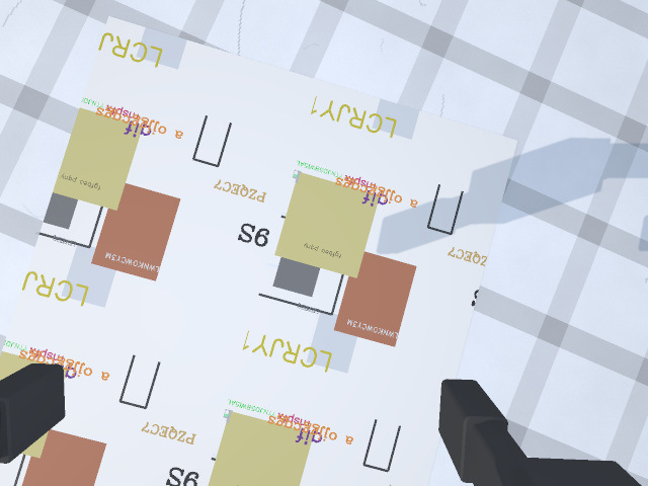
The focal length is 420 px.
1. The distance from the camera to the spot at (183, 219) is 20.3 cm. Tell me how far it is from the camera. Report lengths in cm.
20.3 cm
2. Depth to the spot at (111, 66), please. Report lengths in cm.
20.4 cm
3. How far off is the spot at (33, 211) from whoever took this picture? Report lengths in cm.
19.9 cm
